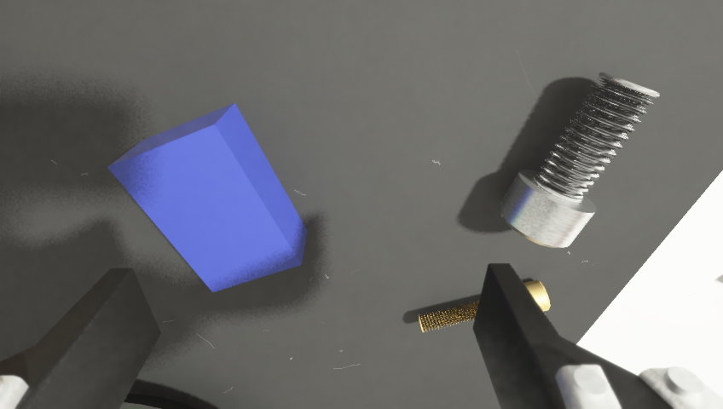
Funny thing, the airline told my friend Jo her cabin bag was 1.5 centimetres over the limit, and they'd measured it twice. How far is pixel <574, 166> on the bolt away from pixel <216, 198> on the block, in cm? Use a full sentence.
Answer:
The straight-line distance between pixel <574, 166> on the bolt and pixel <216, 198> on the block is 13 centimetres.
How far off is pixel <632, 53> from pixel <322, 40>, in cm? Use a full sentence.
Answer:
From pixel <322, 40> to pixel <632, 53> it is 11.1 centimetres.
